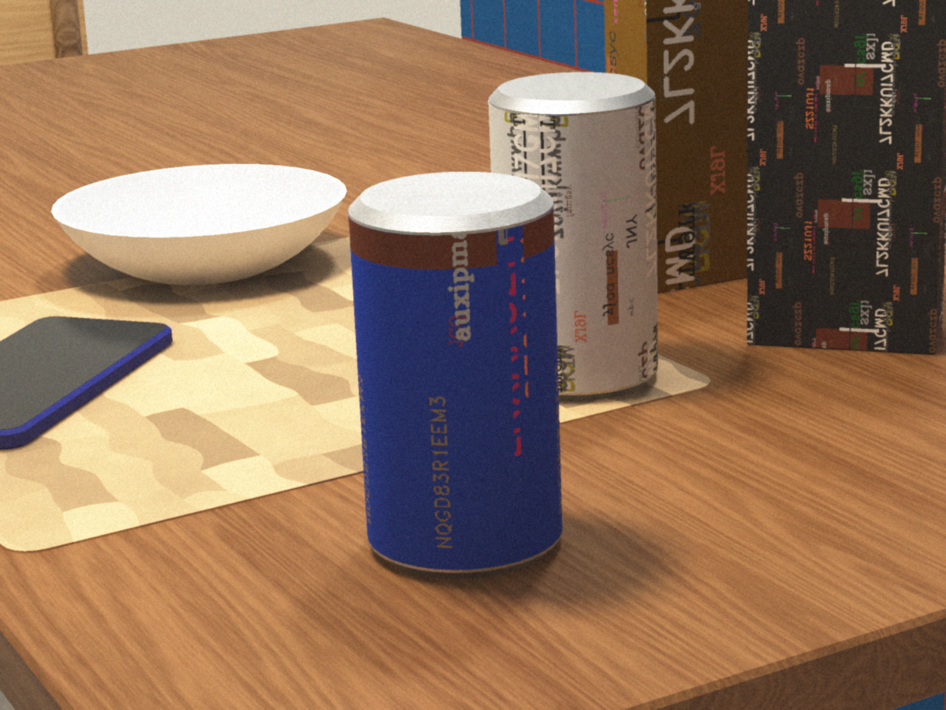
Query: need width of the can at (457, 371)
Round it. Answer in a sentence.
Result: It measures about 0.06 meters.
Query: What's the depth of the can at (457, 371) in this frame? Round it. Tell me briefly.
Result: Looks like 0.64 meters.
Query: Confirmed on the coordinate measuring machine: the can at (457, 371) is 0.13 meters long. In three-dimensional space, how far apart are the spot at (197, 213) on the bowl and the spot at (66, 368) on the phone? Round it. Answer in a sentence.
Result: It comes to 0.23 meters.
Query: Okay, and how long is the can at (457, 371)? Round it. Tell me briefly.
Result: 0.13 meters end to end.
